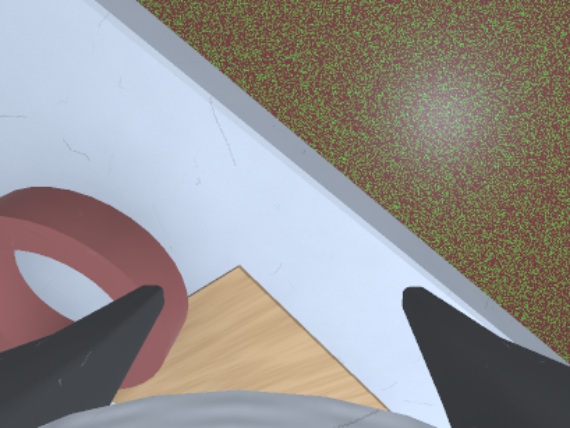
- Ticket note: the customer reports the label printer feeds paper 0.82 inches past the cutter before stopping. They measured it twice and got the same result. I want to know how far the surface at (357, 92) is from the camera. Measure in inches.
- 29 inches
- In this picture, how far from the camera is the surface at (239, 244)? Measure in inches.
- 6 inches
